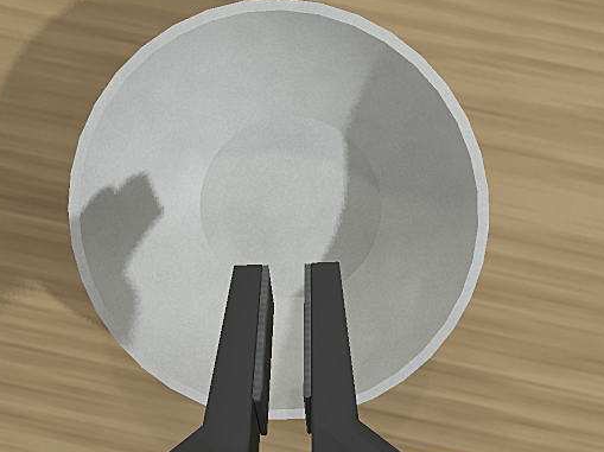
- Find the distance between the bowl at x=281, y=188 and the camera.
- 0.2 metres
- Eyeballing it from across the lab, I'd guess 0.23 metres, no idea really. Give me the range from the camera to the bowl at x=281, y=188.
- 0.2 metres
